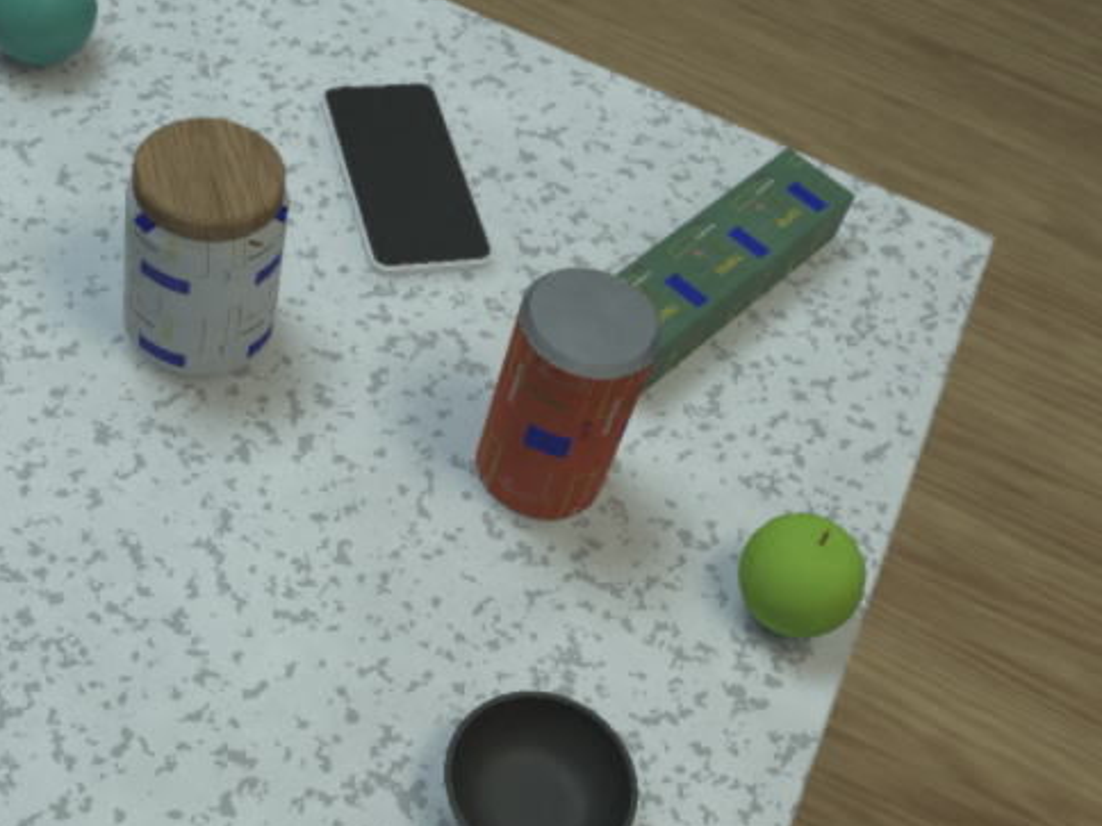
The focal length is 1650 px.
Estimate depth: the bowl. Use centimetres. 73 centimetres
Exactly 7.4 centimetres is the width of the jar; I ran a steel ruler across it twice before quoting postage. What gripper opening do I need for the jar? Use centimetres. 7.4 centimetres
